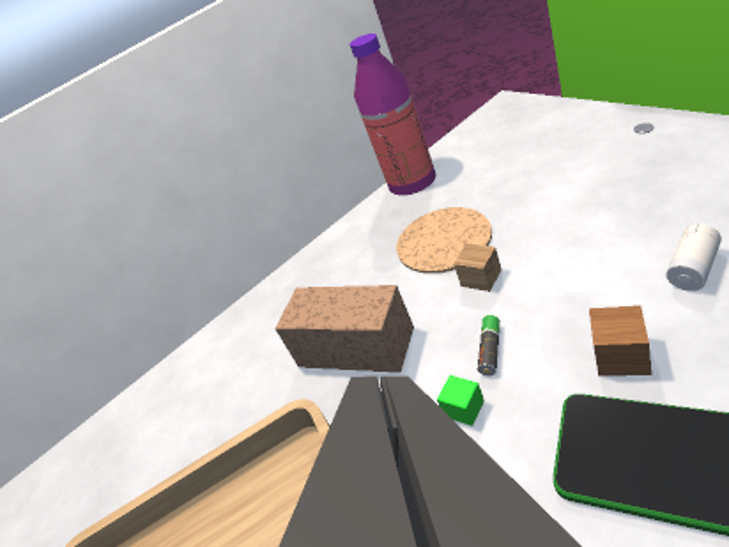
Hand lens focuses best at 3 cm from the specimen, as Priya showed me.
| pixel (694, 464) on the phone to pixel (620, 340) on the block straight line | 8 cm |
